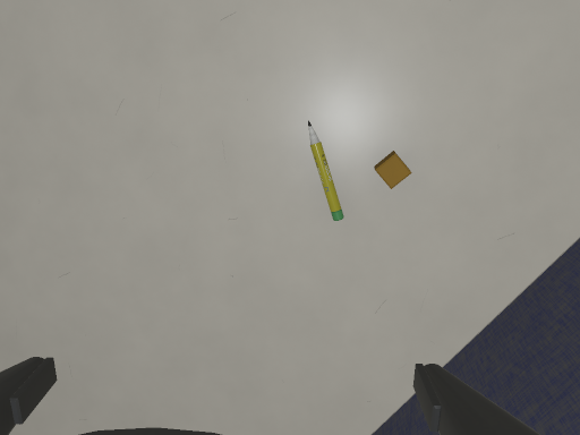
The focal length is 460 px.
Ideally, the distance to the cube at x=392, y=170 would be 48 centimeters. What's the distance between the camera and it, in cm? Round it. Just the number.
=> 37
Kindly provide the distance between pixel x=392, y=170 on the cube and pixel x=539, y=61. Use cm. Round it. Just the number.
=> 14
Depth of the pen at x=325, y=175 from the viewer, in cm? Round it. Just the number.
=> 39
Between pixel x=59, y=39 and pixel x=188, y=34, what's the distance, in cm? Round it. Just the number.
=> 12
